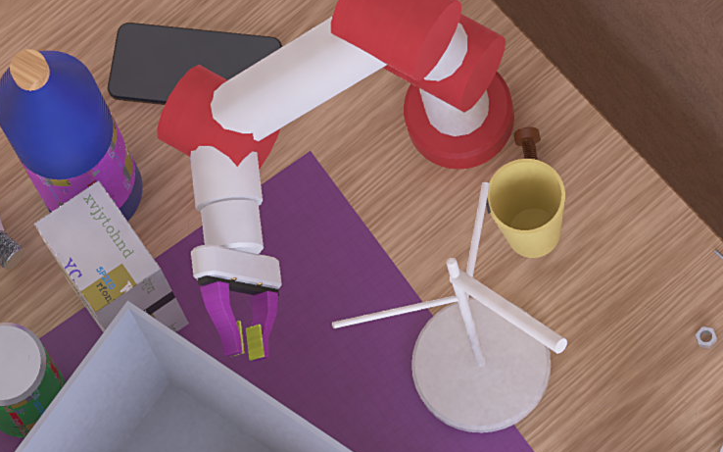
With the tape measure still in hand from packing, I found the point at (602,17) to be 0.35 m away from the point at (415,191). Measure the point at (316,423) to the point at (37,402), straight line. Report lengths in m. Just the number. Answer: 0.34
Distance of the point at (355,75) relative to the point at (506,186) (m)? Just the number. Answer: 0.32
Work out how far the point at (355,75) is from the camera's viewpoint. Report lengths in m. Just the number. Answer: 4.55
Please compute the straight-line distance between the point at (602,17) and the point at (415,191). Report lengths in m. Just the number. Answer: 0.35
